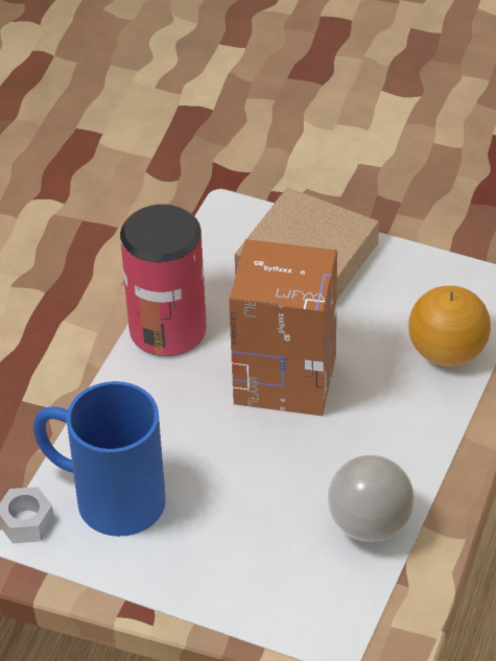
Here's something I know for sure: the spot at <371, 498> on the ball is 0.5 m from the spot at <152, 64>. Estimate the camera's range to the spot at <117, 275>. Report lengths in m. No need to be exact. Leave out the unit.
1.5
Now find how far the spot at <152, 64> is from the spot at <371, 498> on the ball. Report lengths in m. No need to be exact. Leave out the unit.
0.5
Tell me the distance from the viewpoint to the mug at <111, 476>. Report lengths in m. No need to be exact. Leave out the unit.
1.3
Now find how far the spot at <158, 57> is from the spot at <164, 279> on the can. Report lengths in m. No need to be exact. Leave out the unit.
0.3
